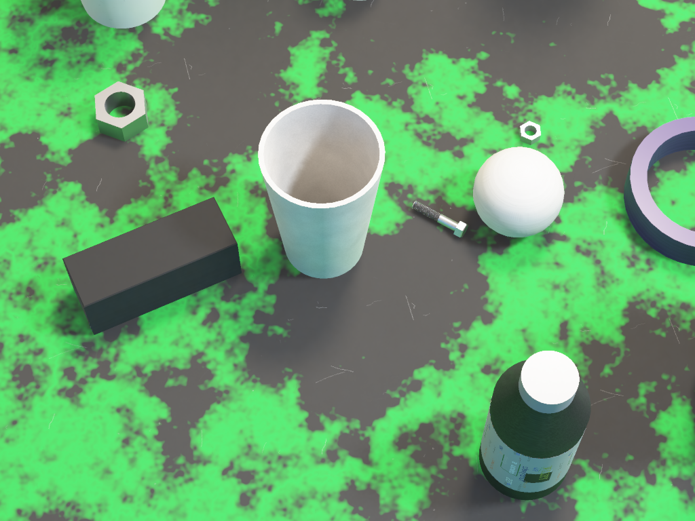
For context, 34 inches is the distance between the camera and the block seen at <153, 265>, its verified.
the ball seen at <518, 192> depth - 34 inches
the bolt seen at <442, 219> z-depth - 36 inches
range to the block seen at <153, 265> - 34 inches
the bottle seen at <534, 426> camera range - 30 inches
